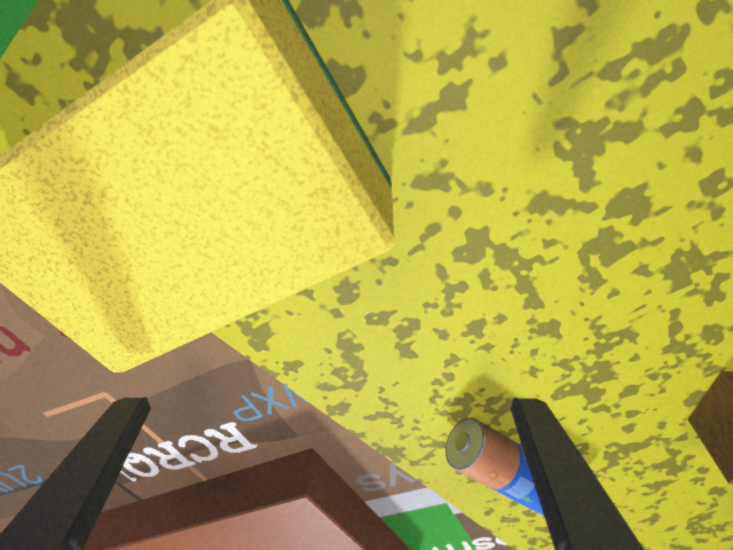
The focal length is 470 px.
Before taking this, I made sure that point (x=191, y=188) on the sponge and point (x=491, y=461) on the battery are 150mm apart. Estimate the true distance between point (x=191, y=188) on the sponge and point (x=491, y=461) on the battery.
150mm

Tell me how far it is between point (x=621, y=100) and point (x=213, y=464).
218mm

